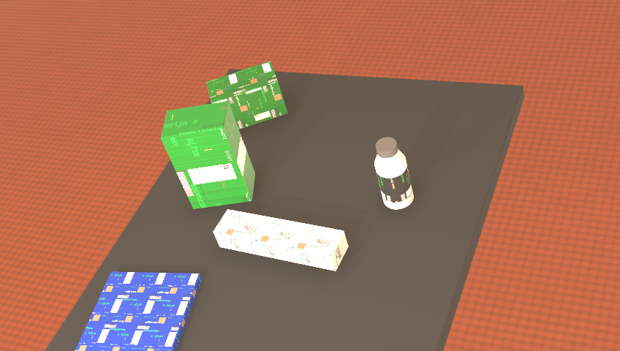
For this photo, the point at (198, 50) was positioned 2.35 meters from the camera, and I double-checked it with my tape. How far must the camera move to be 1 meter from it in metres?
1.35 meters

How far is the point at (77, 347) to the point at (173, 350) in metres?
Approx. 0.12 meters

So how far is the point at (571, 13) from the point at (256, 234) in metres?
Approx. 1.35 meters

